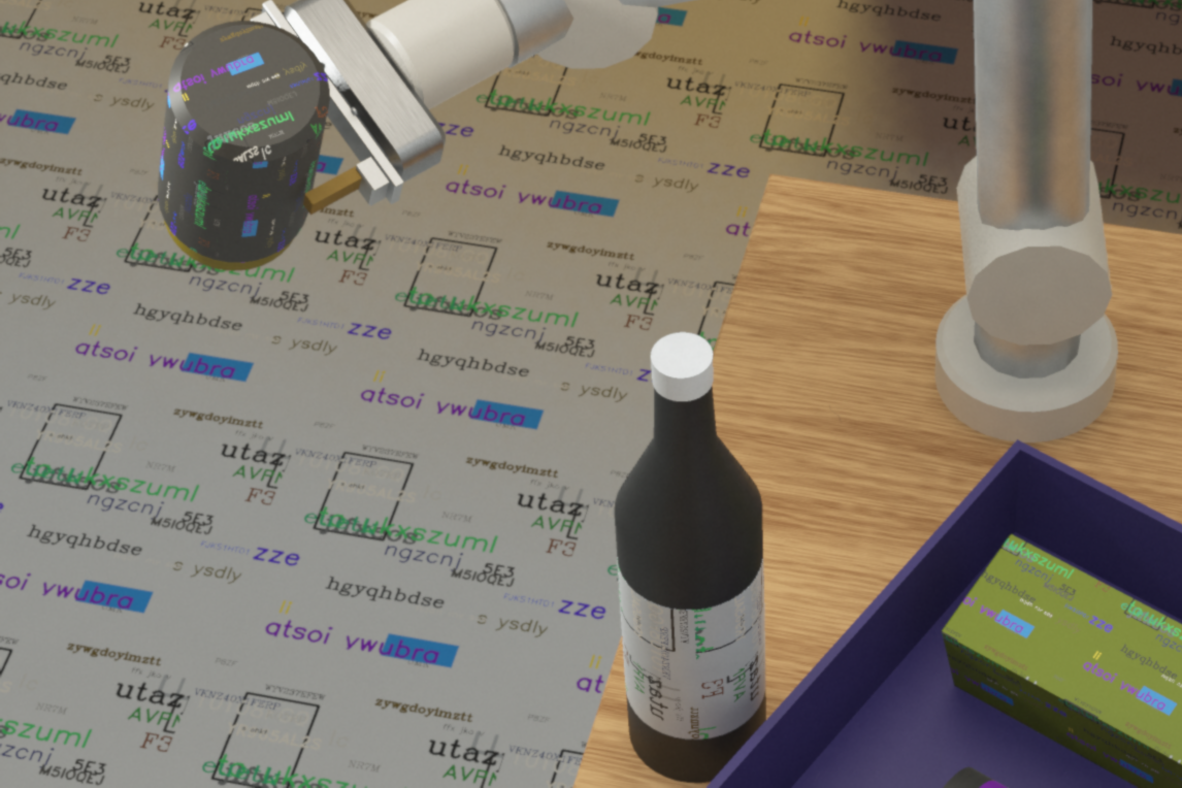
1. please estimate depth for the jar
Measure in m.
1.85 m
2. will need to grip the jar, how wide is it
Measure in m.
0.08 m
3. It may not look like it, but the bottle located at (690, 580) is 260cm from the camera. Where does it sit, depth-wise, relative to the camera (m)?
2.6 m
